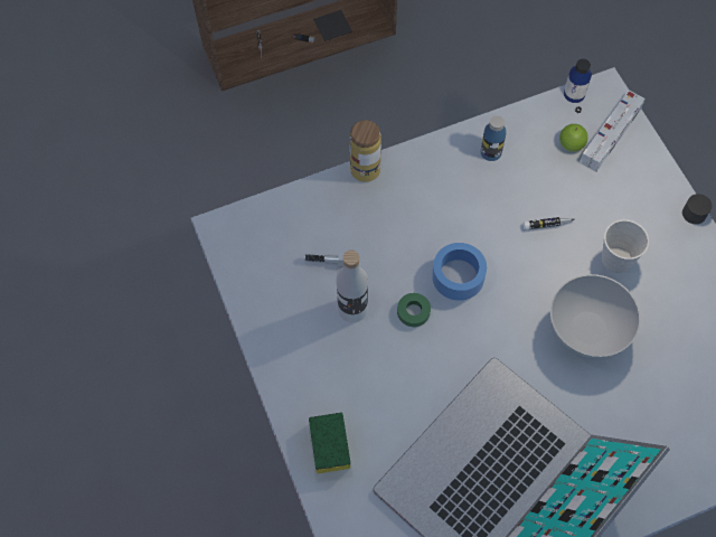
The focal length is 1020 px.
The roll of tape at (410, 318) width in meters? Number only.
0.06
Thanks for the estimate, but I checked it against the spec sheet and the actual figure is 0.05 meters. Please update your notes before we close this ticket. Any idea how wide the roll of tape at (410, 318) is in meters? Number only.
0.05
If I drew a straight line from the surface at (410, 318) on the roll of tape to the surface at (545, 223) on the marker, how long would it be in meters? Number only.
0.28
